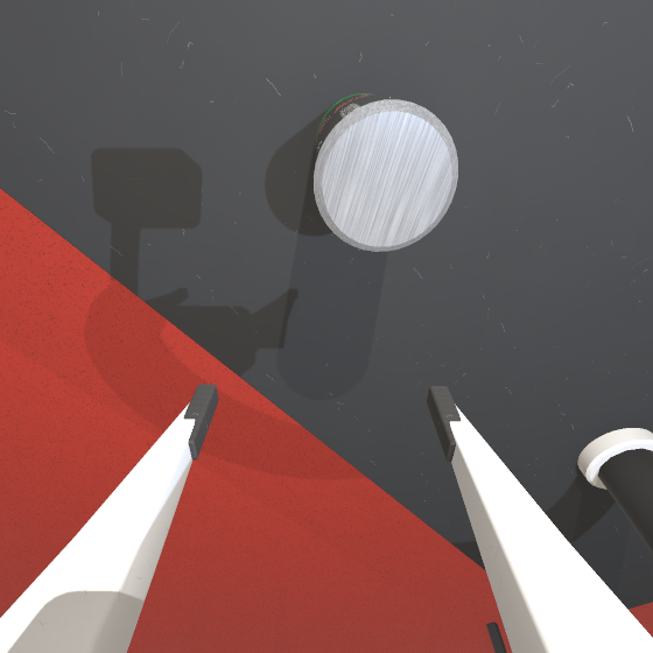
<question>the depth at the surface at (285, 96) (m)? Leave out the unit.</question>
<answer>0.256</answer>
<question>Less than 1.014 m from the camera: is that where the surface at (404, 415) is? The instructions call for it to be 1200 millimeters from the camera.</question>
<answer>Yes</answer>
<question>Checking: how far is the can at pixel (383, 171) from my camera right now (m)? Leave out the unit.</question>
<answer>0.168</answer>
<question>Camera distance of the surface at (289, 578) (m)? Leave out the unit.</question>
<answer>1.854</answer>
